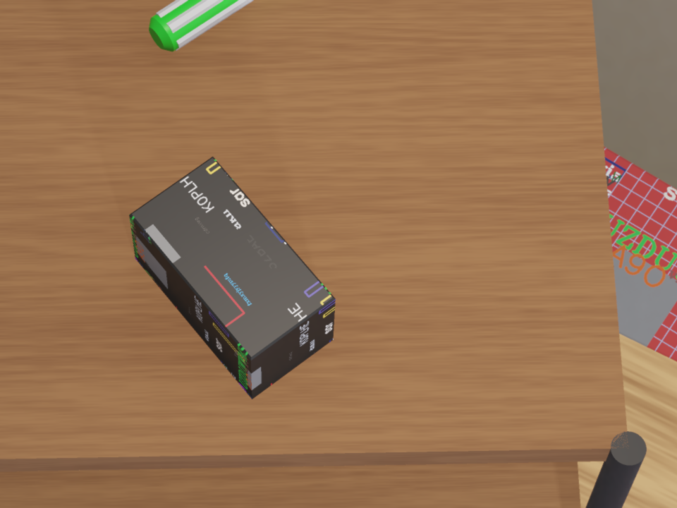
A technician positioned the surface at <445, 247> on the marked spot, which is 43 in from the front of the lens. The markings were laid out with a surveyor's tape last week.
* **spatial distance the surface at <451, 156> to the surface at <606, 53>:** 42.2 in
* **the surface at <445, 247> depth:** 43 in
